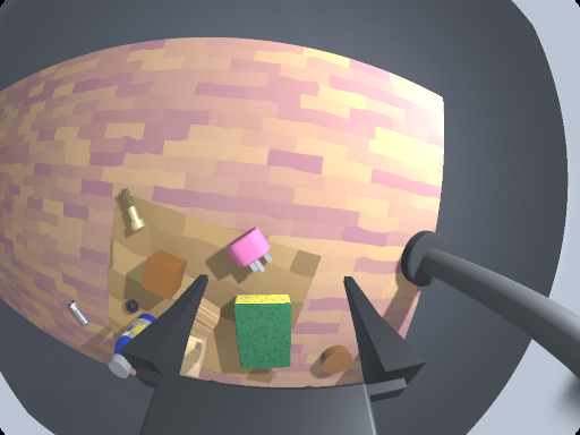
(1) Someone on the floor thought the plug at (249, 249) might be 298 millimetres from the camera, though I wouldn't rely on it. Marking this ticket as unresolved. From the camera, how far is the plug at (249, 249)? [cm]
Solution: About 24.6cm.
